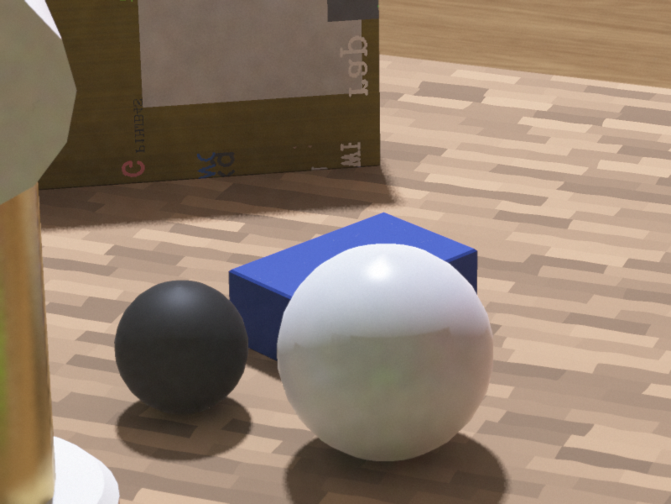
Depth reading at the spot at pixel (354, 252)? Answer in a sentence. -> The distance between the lens and the spot at pixel (354, 252) is 86.8 cm.
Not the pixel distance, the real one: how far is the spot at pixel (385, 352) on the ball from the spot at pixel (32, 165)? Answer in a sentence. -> A straight line from the spot at pixel (385, 352) on the ball to the spot at pixel (32, 165) would be 15.8 cm long.
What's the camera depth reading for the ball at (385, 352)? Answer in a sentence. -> The camera is separated from the ball at (385, 352) by 84.4 cm.
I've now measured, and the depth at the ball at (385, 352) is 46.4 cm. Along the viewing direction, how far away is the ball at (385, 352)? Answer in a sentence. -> The camera is separated from the ball at (385, 352) by 46.4 cm.
